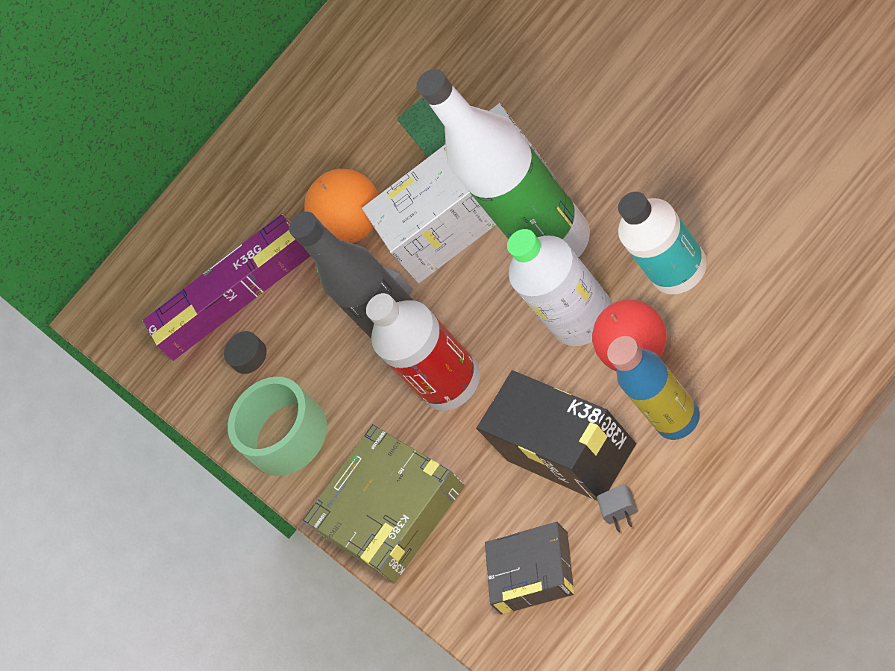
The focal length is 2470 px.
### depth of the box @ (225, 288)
About 270 cm

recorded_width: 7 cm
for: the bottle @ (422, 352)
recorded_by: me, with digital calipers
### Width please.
7 cm

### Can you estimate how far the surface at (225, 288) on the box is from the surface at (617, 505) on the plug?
About 59 cm

